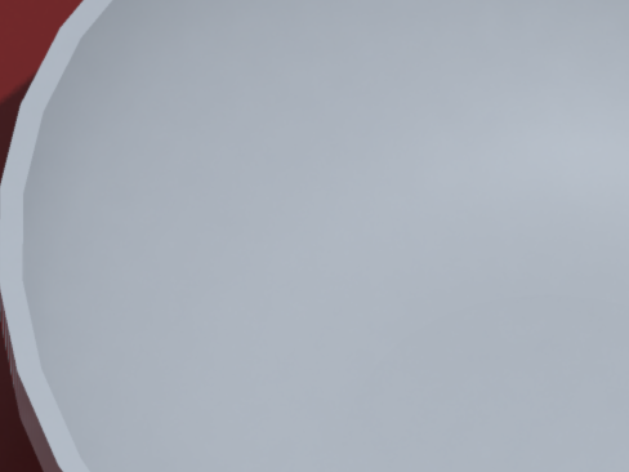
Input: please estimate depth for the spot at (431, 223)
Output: Maybe 76.2 centimetres.
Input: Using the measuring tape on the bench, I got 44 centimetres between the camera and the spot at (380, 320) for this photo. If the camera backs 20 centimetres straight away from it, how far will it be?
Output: That comes to 64 centimetres.
